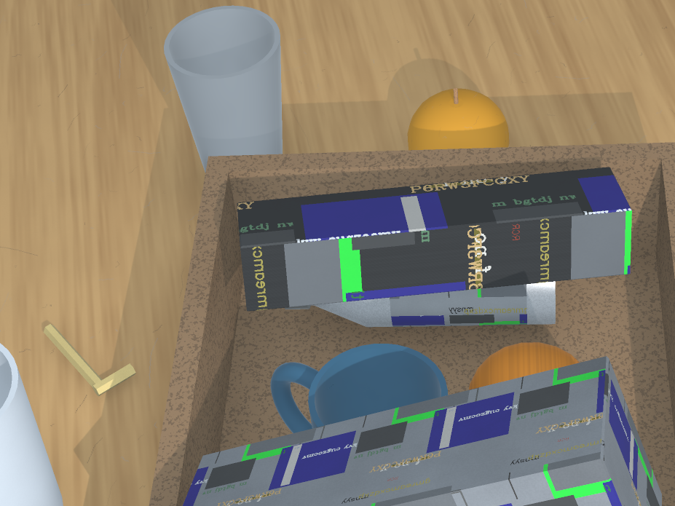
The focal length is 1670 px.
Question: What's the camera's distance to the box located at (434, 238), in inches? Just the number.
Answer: 32.9

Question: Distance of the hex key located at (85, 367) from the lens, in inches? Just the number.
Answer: 36.4

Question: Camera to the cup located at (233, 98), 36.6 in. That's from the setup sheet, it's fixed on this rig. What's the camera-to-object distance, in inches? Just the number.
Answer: 36.6

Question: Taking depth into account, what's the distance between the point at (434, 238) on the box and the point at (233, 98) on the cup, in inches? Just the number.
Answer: 6.8

